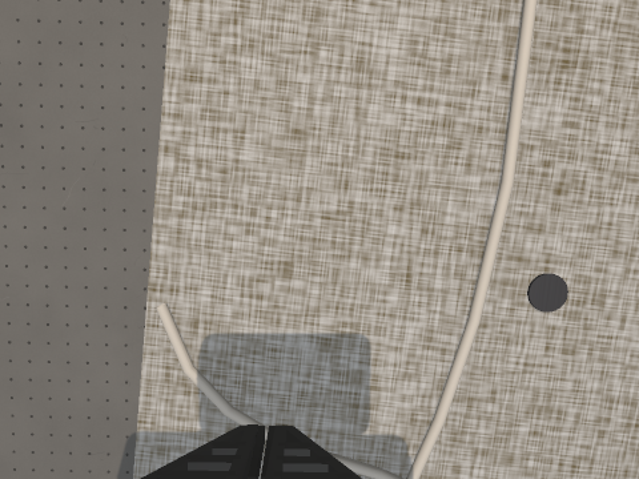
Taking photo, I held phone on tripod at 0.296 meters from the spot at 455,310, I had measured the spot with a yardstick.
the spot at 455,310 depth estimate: 0.296 meters
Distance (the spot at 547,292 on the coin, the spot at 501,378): 0.06 meters
